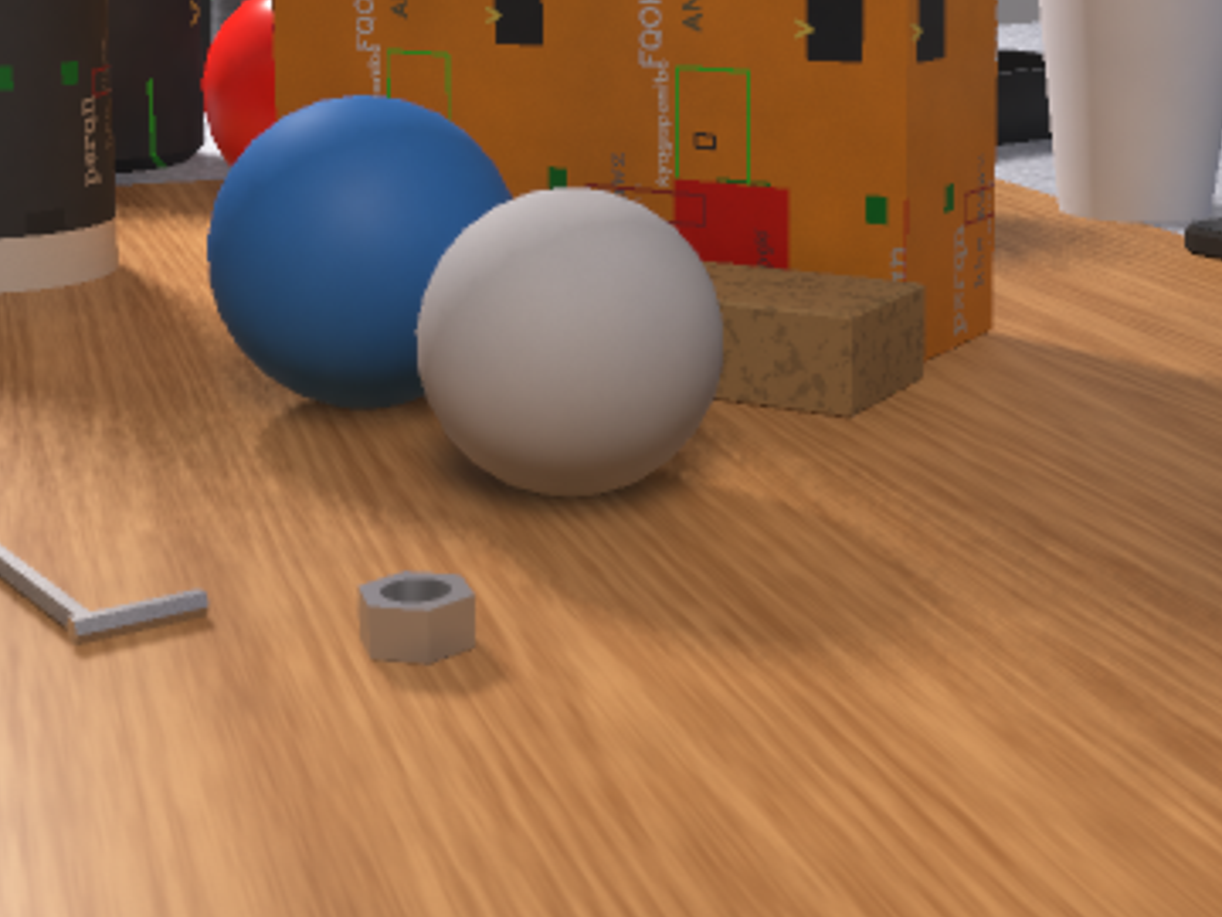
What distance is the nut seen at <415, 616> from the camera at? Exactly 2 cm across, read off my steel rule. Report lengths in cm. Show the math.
Physical span: about 2.0 cm (as stated)
Edges: (361, 618), (473, 618)
Span in pixels = 473 - 361 = 112 px
Focal length: about 2170 px
Depth = focal length * physical span / span in pixels = 2170 * 2.0 / 112 = 38.8 cm
